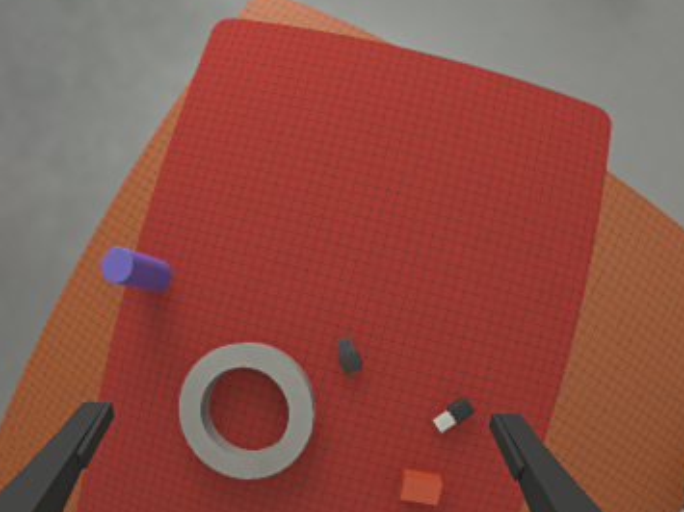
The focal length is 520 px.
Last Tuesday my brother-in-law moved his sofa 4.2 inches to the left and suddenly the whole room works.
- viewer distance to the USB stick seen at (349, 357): 16 inches
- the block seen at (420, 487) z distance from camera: 15 inches
